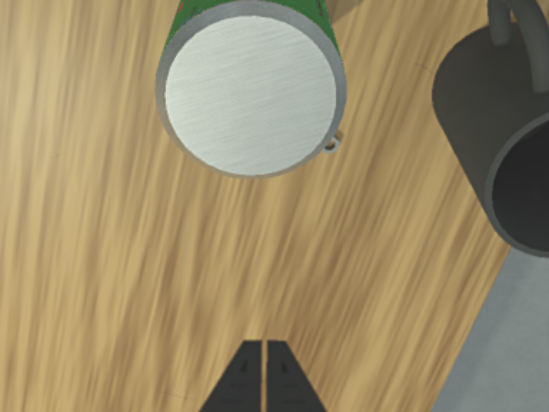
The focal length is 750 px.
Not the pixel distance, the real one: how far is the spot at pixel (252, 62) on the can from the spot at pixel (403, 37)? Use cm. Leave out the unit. 14.6
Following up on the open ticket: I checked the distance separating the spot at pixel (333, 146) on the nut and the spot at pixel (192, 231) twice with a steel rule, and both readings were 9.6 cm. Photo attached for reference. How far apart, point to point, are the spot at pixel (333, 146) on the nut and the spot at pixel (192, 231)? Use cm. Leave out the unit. 9.6
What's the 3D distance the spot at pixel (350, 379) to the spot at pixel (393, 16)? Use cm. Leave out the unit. 24
